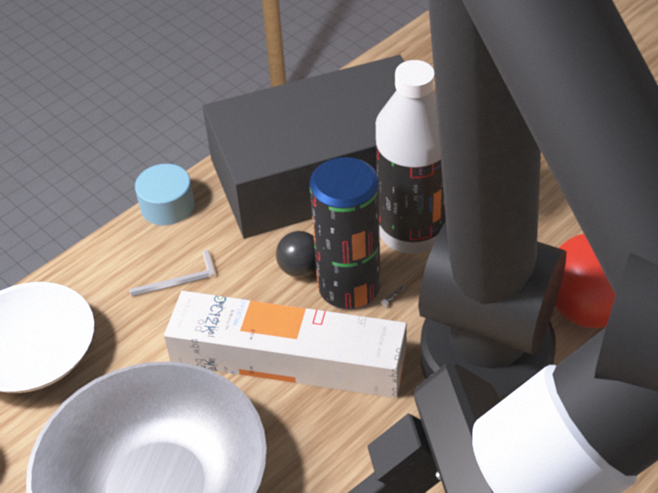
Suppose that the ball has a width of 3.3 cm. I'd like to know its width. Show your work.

Real span: about 3.3 cm (as stated)
No estimate is needed, so the answer is 3.3 cm.
